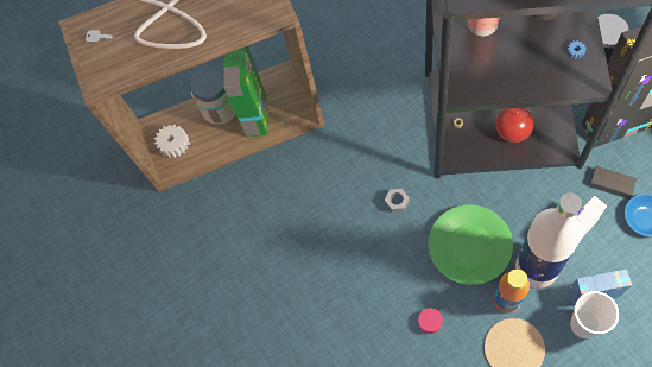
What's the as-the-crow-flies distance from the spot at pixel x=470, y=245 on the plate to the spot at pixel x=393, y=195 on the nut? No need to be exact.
17 cm

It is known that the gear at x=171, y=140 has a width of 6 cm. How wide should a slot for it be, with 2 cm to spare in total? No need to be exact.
8 cm

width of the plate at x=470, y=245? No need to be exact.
15 cm

